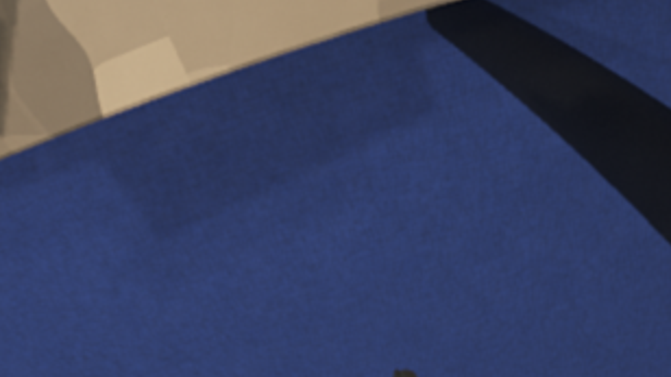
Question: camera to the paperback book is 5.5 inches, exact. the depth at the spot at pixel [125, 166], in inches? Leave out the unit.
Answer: 41

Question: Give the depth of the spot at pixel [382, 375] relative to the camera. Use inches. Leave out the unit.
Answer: 54

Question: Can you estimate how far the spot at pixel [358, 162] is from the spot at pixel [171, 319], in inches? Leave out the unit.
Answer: 20

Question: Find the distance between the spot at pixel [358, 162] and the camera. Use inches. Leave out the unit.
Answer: 43

